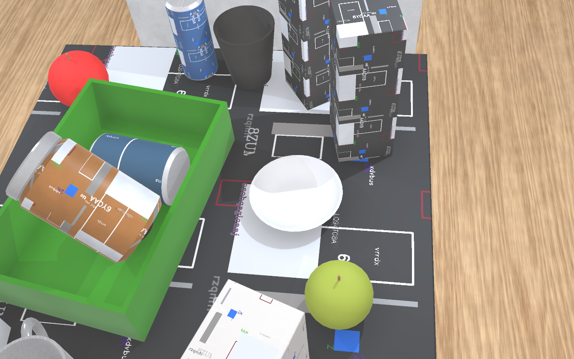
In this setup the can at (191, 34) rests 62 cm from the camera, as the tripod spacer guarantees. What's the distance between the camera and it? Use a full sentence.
The depth of the can at (191, 34) is 62 cm.
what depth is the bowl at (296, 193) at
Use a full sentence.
The distance between the lens and the bowl at (296, 193) is 57 cm.
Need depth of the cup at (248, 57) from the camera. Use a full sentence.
The z-distance from the camera to the cup at (248, 57) is 61.5 cm.
